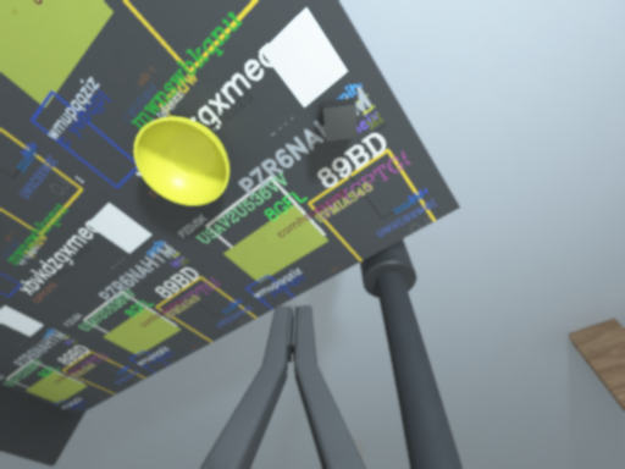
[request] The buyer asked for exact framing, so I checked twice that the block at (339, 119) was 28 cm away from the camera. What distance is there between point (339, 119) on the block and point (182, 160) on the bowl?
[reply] approx. 17.7 cm
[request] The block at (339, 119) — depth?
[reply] 28 cm
